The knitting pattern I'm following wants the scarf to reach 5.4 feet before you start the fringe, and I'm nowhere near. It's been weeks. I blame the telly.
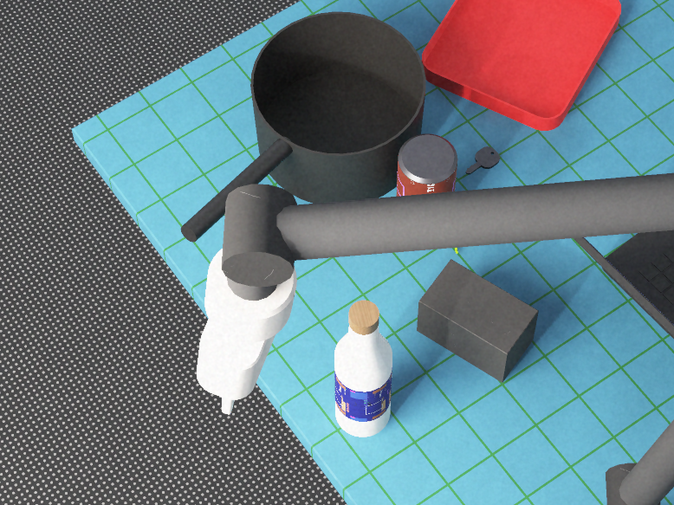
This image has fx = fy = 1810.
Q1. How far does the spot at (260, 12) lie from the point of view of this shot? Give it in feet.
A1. 10.6

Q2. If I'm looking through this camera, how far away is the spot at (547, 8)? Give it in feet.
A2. 7.4

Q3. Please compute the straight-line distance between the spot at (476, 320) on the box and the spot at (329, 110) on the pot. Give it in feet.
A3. 1.2

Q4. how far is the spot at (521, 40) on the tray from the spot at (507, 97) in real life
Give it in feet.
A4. 0.3

